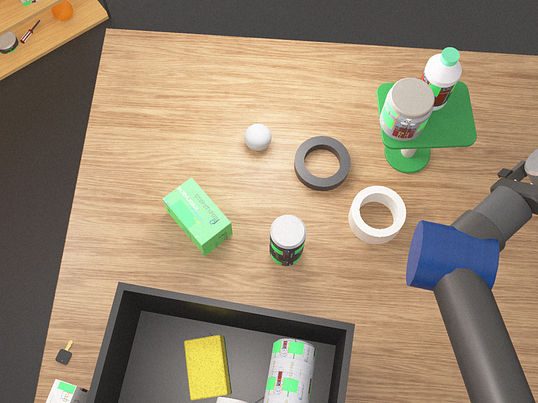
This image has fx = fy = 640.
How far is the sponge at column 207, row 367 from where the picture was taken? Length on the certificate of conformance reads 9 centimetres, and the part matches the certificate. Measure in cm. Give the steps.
True size: about 9.0 cm (as stated)
Endpoints: (203, 337), (211, 396)
Size in pixels = sqrt((211 - 203)^2 + (396 - 337)^2) = 60 px
Depth = focal length * true size / size in pixels = 640 * 9.0 / 60 = 96.0 cm
